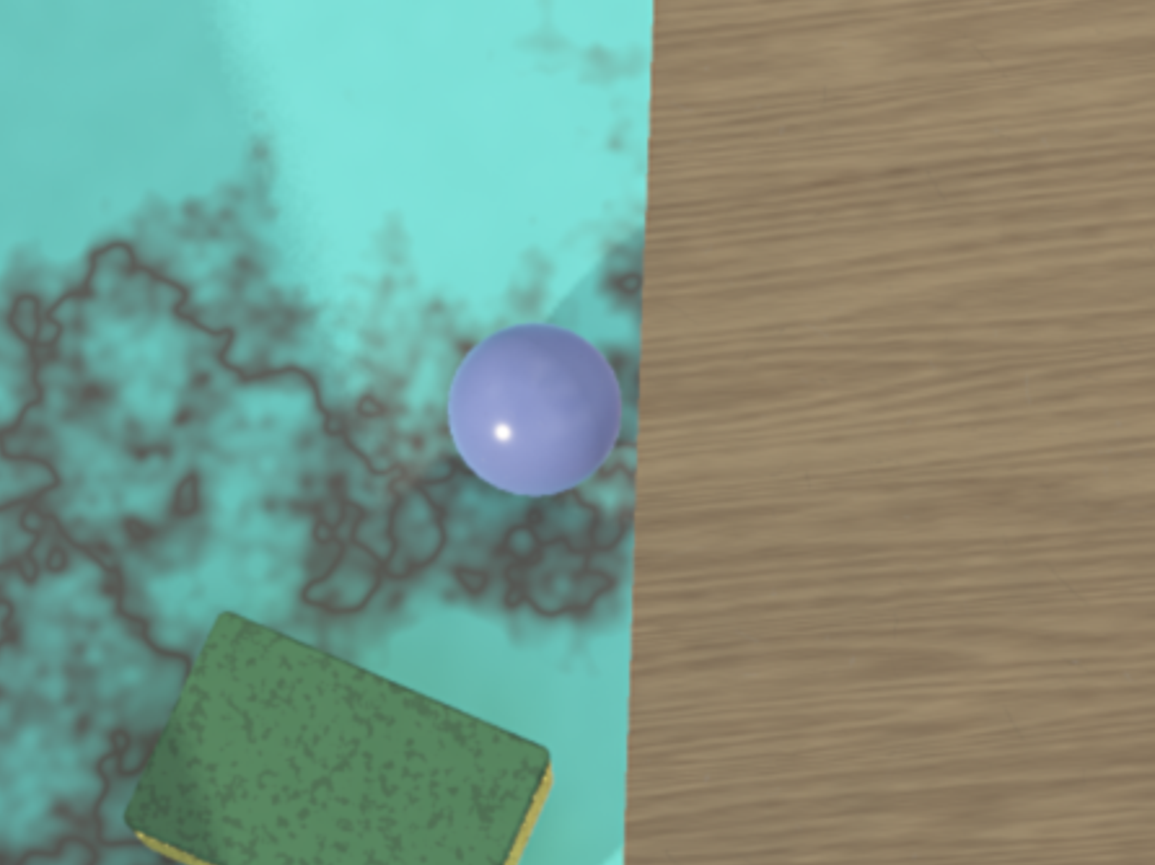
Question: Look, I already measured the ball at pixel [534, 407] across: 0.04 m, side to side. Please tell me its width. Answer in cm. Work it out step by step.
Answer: Real size = 4.0 cm (from the question)
Answer: 4.0 cm
